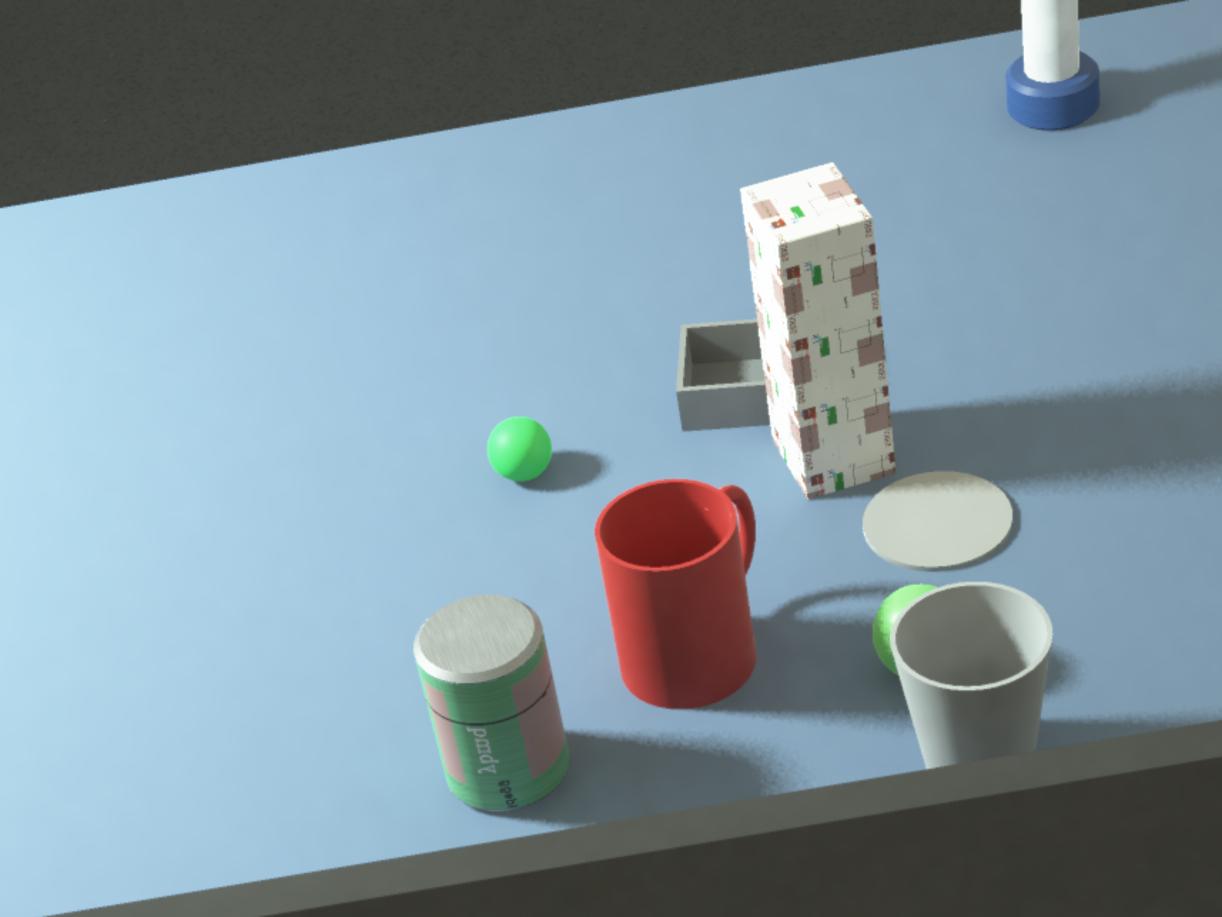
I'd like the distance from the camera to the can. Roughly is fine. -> 5ft
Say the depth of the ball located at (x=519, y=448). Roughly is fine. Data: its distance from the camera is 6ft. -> 6ft
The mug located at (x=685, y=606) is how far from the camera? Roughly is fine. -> 5ft
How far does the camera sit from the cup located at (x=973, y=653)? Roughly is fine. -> 5ft
